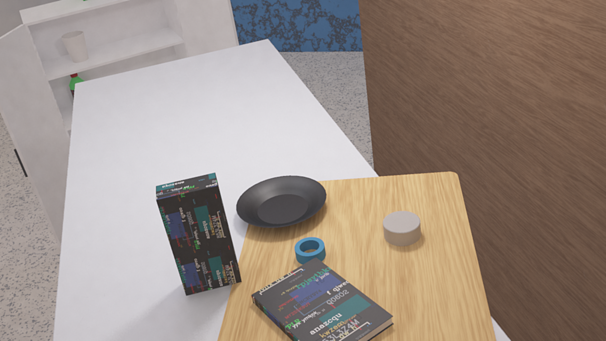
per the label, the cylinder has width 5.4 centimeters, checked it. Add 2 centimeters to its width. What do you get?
7.4 centimeters.
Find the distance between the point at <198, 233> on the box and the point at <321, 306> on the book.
19.3 centimeters.
